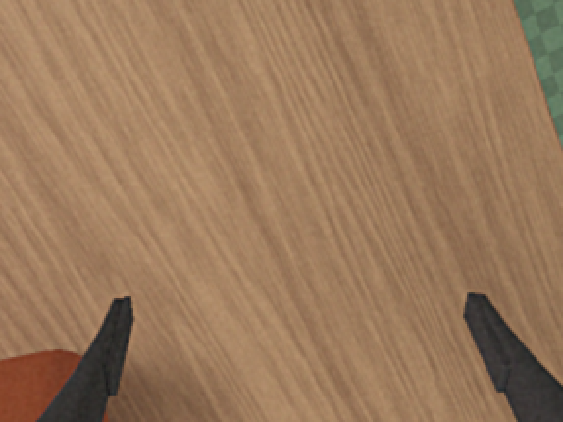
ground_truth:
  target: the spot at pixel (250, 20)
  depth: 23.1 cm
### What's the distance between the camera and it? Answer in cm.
23.1 cm.

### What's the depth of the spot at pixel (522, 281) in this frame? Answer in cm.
29 cm.

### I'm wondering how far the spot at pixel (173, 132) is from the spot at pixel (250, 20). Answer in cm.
5 cm.

